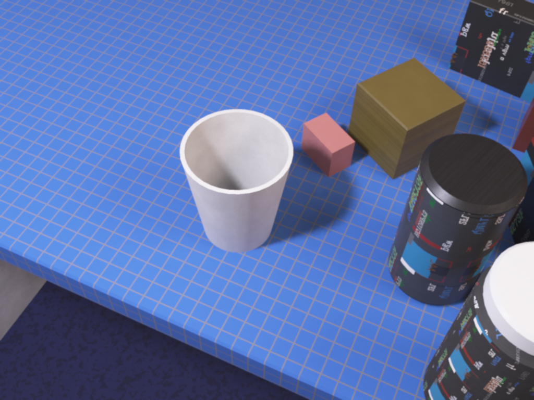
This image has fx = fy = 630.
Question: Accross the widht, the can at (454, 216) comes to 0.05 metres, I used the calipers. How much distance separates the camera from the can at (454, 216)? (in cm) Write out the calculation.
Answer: Physical size ≈ 5.0 cm (from the question)
Opposite edges: (409, 193), (496, 244)
Apparent size = √((496 - 409)² + (244 - 193)²) = 101 px
Distance = focal length × physical size / apparent size = 630 × 5.0 / 101 = 31.2 cm
